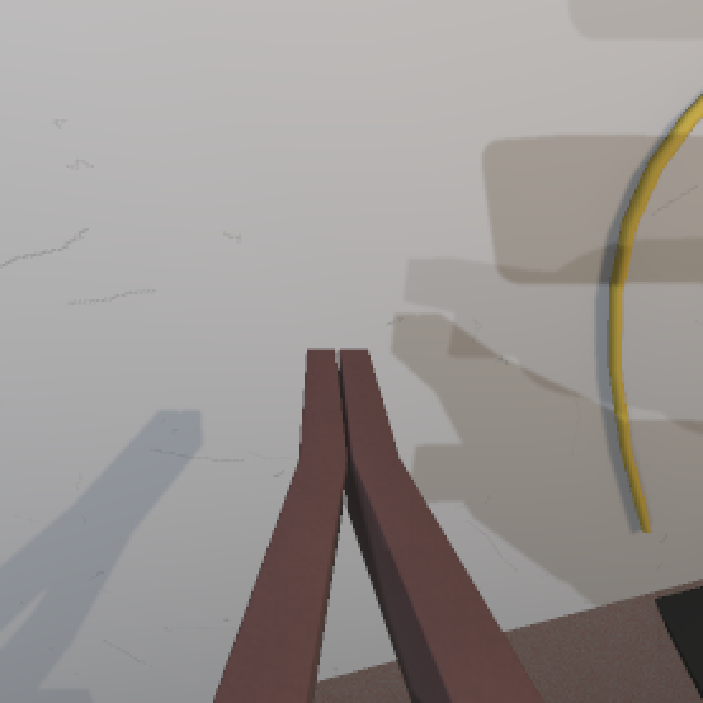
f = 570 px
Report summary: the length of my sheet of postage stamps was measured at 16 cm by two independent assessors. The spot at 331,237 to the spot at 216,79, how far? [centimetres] approx. 4.9 cm
